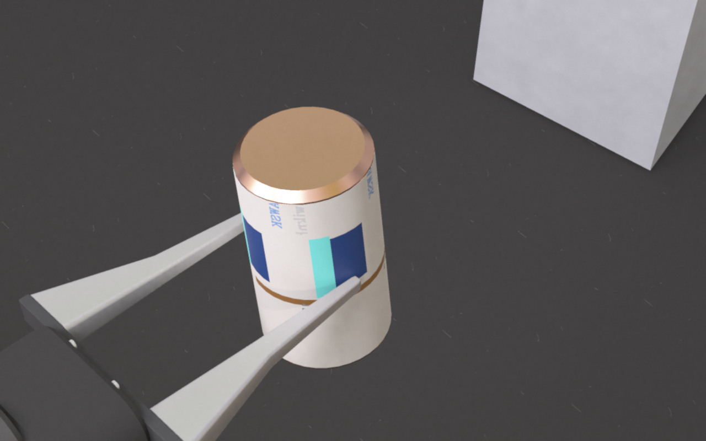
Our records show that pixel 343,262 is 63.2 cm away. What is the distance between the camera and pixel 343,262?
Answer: 63.2 cm
